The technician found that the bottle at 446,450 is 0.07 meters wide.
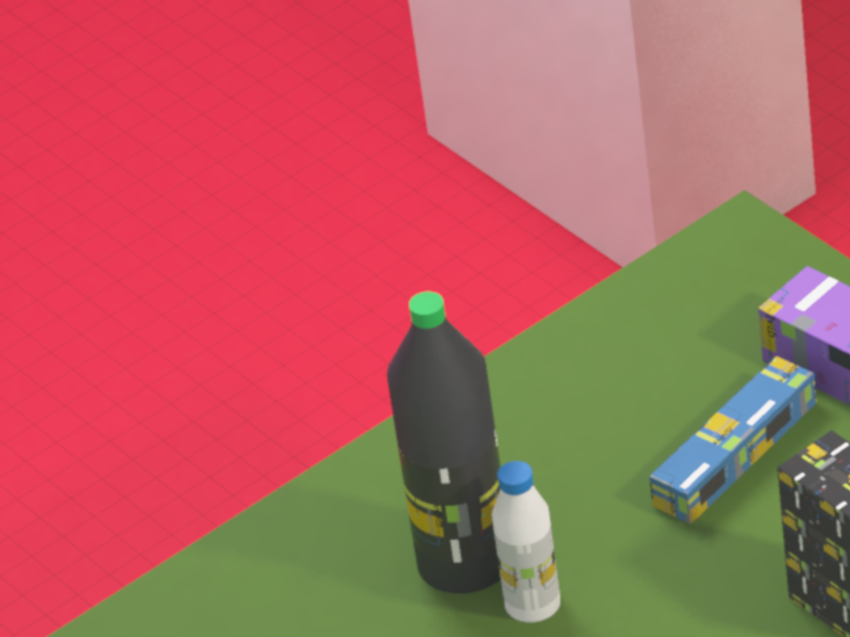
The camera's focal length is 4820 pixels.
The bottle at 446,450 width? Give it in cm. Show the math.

Physical span ~ 7.0 cm (given)
Answer: 7.0 cm
